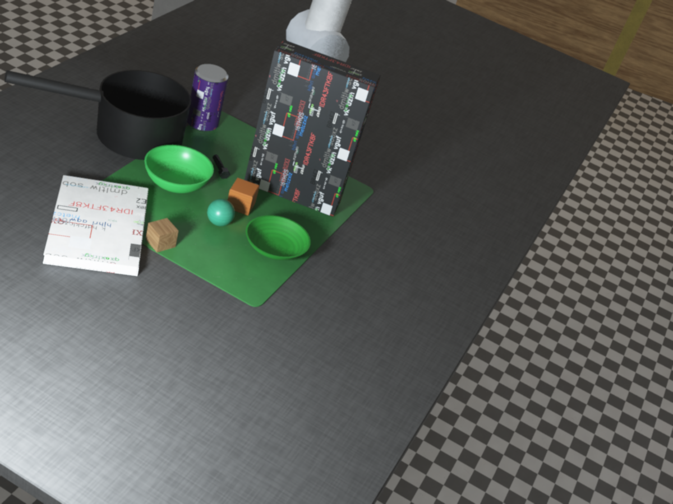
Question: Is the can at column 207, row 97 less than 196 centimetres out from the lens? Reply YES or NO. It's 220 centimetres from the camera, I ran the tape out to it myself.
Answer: NO

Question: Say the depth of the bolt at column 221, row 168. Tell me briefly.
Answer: The distance between the lens and the bolt at column 221, row 168 is 213 centimetres.

